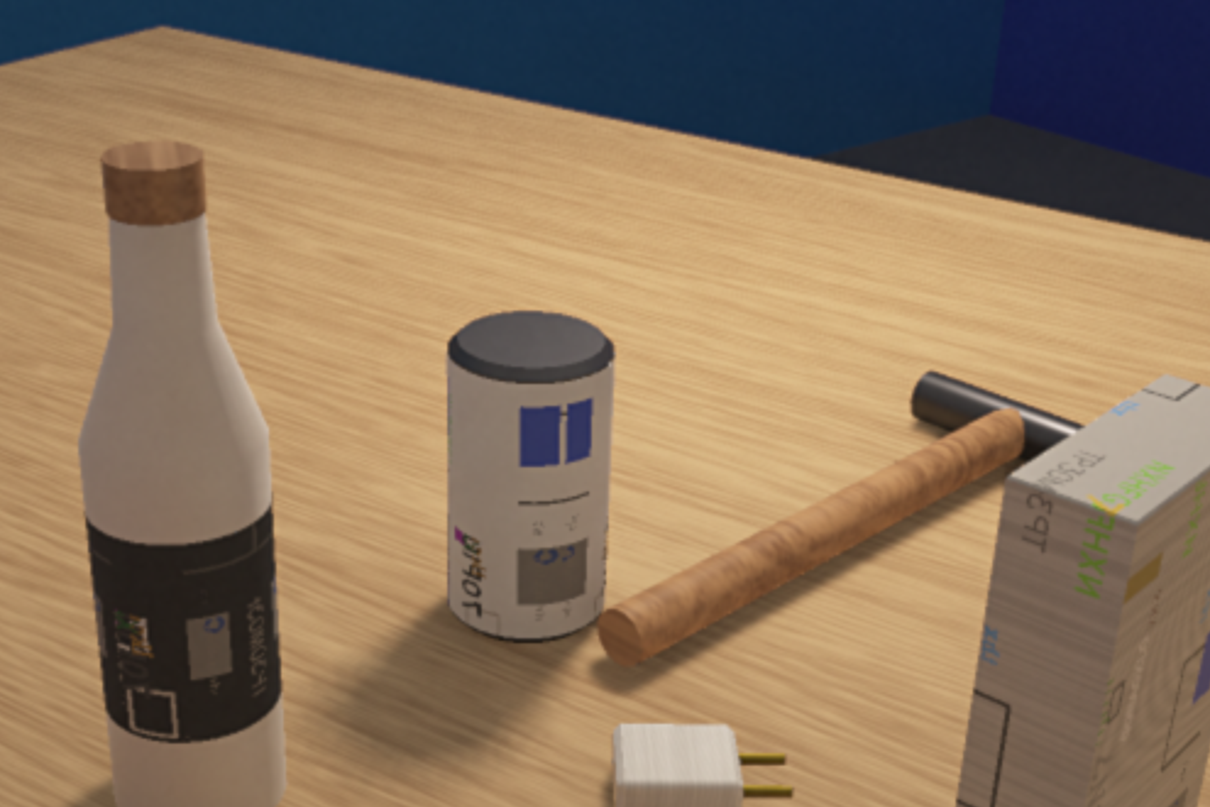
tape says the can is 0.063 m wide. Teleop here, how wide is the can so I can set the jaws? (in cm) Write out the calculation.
Actual size = 6.3 cm (from the question)
So the width is 6.3 cm.
